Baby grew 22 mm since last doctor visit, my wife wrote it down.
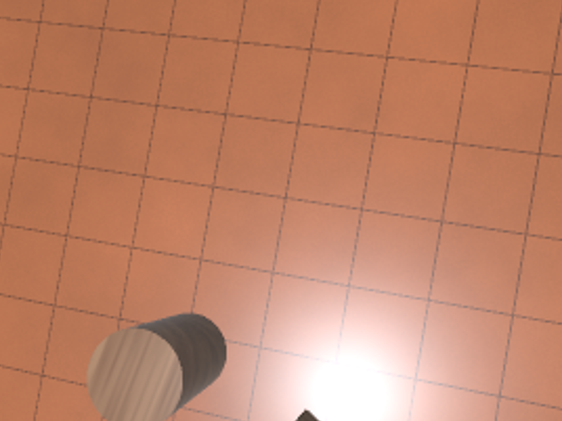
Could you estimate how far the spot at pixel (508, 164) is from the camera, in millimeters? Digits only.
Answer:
190
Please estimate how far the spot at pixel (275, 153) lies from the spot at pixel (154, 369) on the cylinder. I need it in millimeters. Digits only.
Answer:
86
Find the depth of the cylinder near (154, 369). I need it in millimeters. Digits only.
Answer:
150
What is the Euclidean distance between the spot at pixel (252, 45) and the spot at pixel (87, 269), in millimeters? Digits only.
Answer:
100
